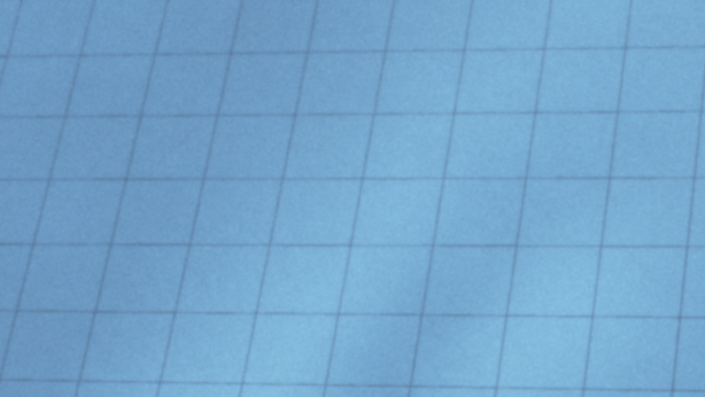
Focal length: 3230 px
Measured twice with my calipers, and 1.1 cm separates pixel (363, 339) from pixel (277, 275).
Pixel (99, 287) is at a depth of 28.8 cm.
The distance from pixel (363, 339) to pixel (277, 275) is 1.1 cm.
